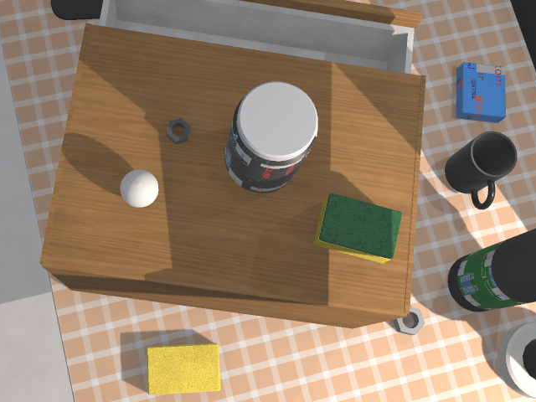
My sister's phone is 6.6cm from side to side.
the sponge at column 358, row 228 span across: 6.1cm.
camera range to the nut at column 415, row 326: 107.1cm.
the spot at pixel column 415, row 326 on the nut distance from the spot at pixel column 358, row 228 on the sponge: 32.9cm.
